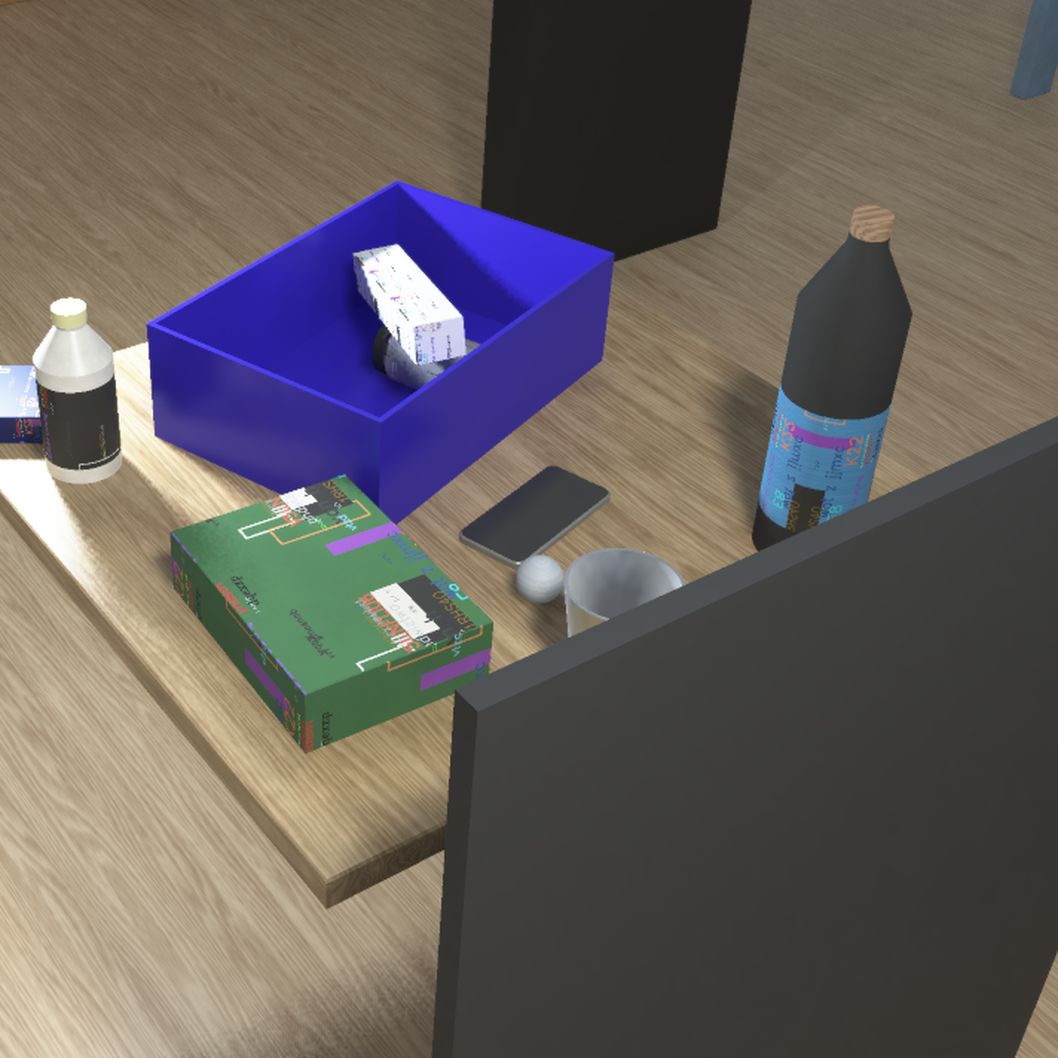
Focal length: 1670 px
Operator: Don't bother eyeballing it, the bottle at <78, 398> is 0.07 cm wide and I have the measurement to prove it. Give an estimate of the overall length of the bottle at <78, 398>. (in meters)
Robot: Approx. 0.17 m.
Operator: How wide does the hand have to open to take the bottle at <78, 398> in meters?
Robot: About 0.07 m, going by the photo. Is 0.07 cm a typo?
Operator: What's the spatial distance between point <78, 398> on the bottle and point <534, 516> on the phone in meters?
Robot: Approx. 0.41 m.
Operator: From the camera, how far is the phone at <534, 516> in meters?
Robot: Approx. 1.45 m.
